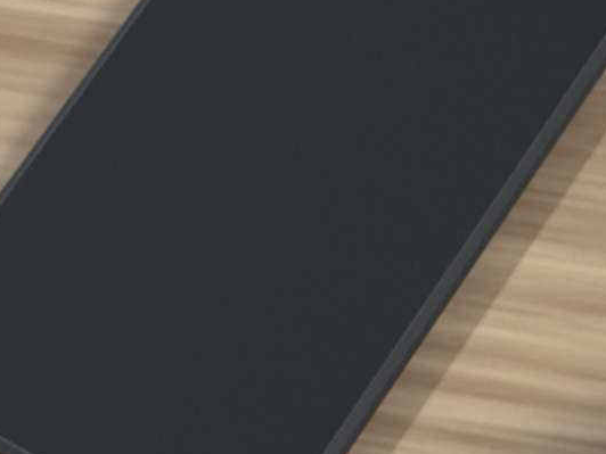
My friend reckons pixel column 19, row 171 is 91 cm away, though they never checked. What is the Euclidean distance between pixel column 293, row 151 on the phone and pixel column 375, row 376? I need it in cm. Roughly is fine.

4 cm

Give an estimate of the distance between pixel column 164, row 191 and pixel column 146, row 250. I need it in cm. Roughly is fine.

1 cm

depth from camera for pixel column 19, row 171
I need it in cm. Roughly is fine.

81 cm

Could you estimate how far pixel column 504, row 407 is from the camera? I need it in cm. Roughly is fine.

79 cm

